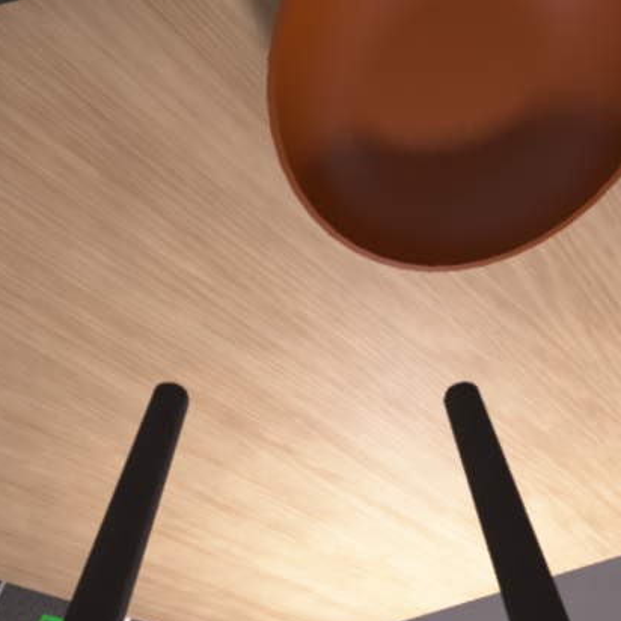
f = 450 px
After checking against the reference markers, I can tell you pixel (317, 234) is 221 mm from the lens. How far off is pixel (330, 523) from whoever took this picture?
397 mm
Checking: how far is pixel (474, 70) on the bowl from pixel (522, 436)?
246 mm
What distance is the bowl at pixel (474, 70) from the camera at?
172 mm
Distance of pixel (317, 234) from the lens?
221 mm
